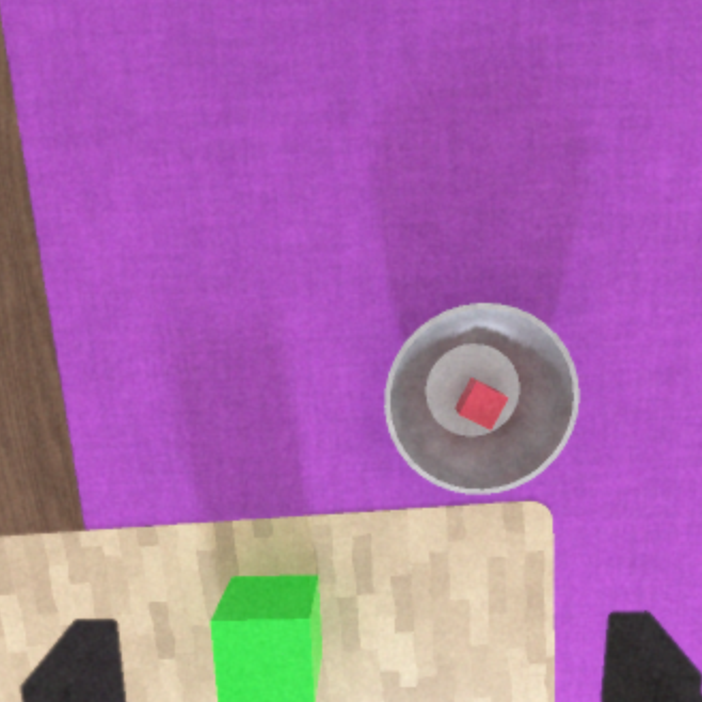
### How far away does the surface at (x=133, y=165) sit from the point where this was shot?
Roughly 386 mm.

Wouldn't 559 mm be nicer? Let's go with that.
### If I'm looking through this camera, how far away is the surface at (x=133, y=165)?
Roughly 386 mm.

